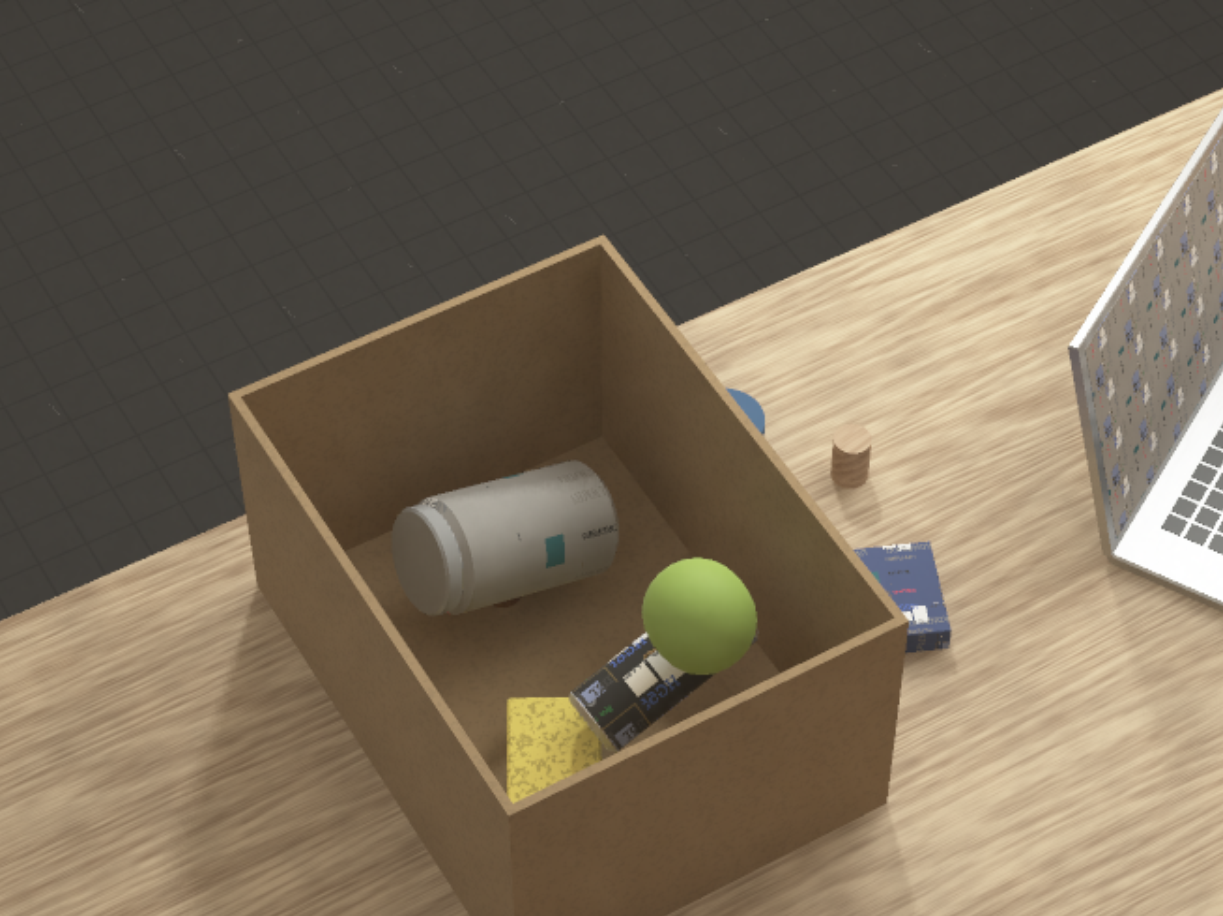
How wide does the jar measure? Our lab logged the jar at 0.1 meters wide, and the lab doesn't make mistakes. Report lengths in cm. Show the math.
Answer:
True size: about 10.0 cm, as given
Answer: 10.0 cm
